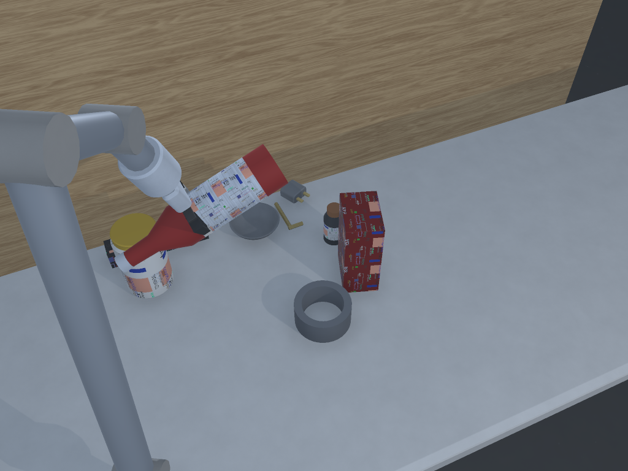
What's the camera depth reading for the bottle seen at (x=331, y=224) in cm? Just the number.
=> 117.6
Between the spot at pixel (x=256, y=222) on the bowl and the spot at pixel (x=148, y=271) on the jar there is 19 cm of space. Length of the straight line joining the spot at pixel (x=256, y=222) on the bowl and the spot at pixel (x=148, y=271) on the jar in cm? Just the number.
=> 19
